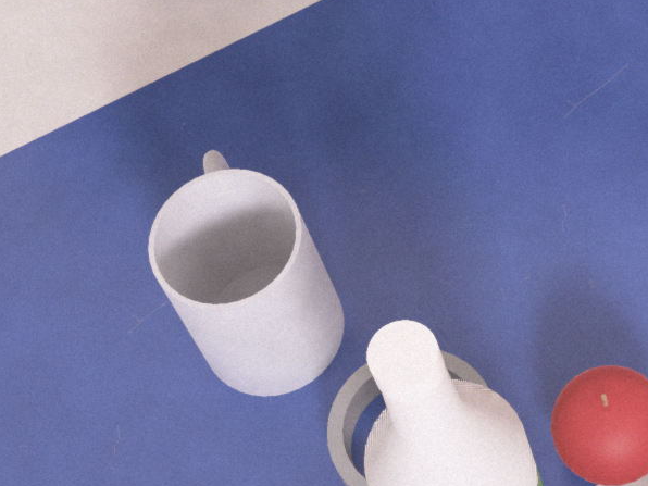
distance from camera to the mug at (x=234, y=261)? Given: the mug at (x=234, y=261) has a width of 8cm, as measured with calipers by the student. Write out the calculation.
True size = 8.0 cm (from the question)
Edge pixels: (180, 315), (310, 236)
Size in pixels = √((310 − 180)² + (315 − 236)²) = 152 px
Focal length ≈ 2270 px
Distance from the camera = focal length × true size ÷ size in pixels = 2270 × 8.0 ÷ 152 = 119.5 cm
